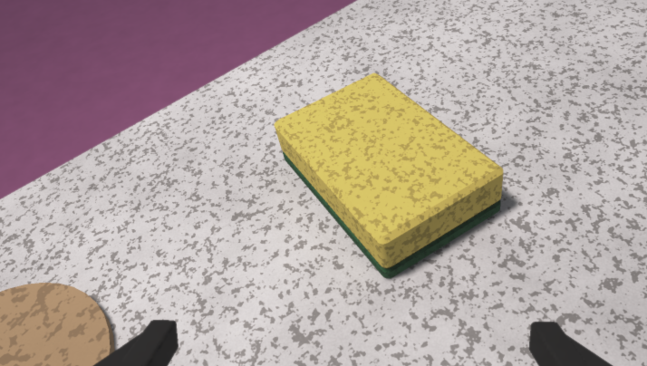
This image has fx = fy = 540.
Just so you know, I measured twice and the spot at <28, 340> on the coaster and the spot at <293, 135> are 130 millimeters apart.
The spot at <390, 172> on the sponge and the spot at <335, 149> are 27 millimeters apart.
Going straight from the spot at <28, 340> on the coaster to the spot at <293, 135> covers 130 millimeters.
